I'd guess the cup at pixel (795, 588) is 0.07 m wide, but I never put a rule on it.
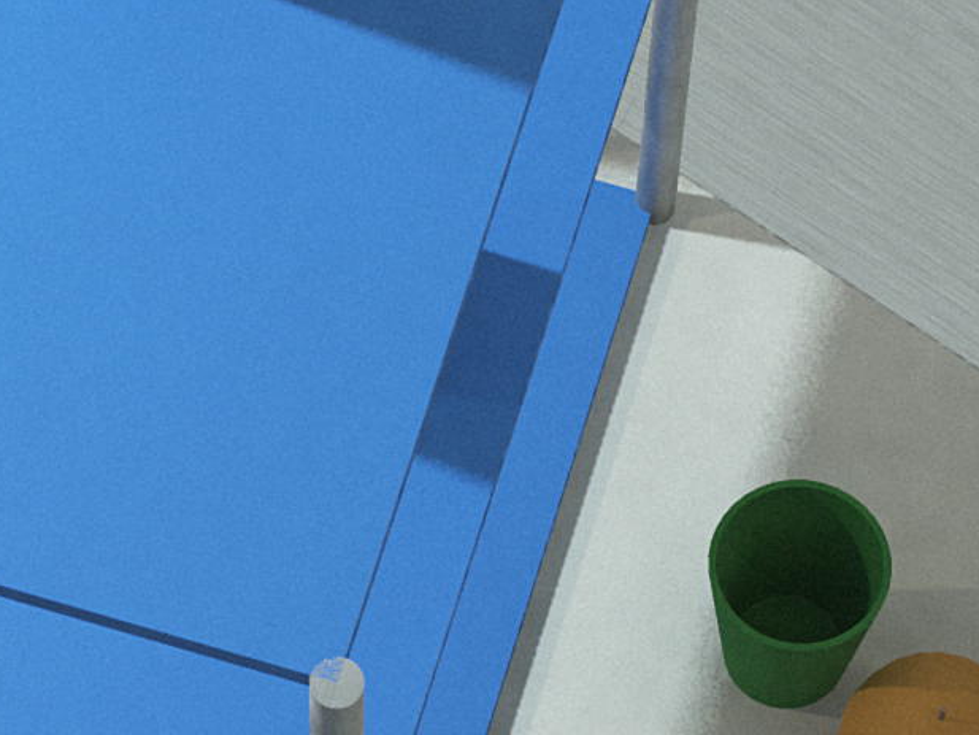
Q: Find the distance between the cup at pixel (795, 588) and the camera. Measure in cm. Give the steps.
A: Physical size: about 7.1 cm
Opposite edges: (709, 545), (866, 633)
Size in the image = sqrt((866 - 709)^2 + (633 - 545)^2) = 180 px
Focal length: about 6680 px
Distance = focal length * physical size / size in the image = 6680 * 7.1 / 180 = 263.5 cm
